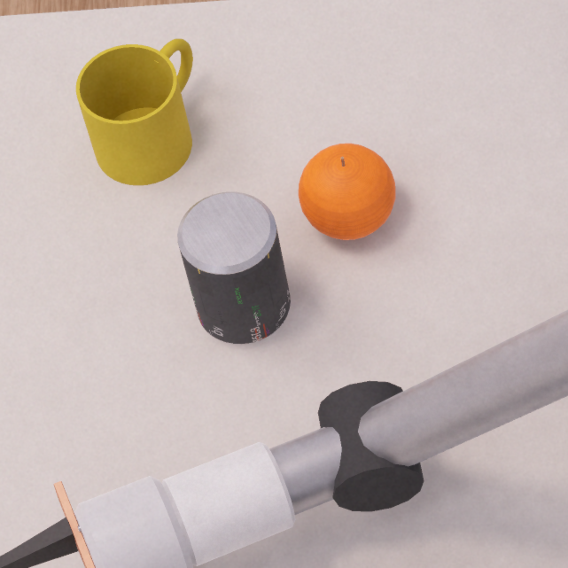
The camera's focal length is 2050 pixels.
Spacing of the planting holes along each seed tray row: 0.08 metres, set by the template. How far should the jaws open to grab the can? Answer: 0.07 metres
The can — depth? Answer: 1.51 metres
